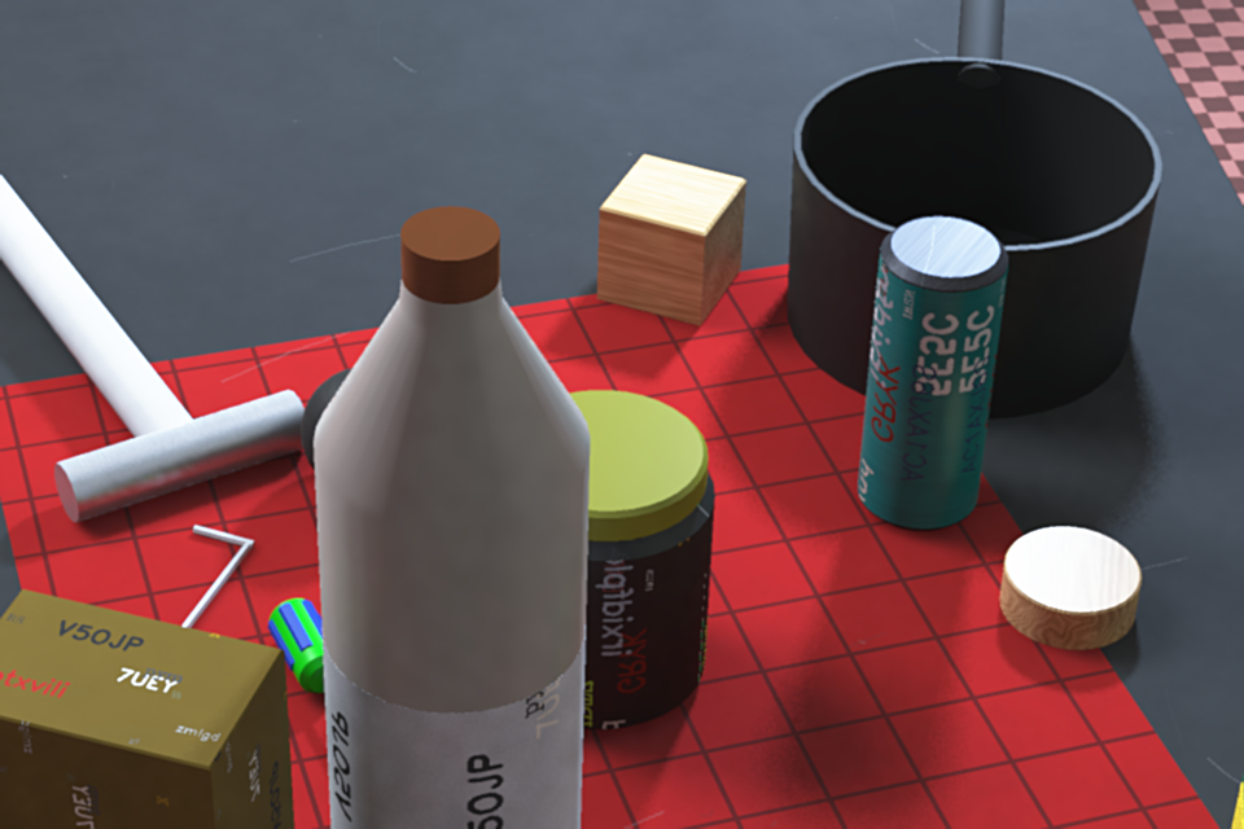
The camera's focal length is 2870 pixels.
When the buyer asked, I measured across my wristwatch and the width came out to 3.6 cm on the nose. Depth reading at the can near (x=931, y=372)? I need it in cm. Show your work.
Physical span ≈ 5.2 cm
Opposite edges: (870, 368), (992, 380)
Span in pixels = √((992 − 870)² + (380 − 368)²) = 123 px
Distance = focal length × physical span / span in pixels = 2870 × 5.2 / 123 = 121.3 cm
